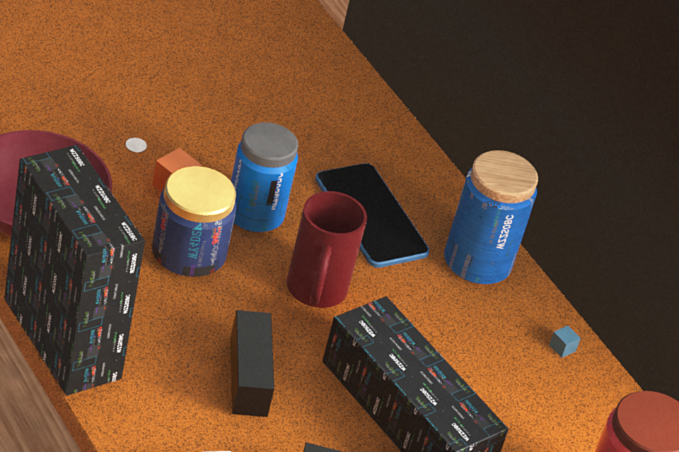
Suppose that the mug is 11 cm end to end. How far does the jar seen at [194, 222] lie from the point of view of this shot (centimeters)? The depth is 197 cm.
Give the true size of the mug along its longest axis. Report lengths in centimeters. 11 cm.
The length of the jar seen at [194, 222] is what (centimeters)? It's 10 cm long.
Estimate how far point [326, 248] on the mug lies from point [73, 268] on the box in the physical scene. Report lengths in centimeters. Straight line: 26 cm.
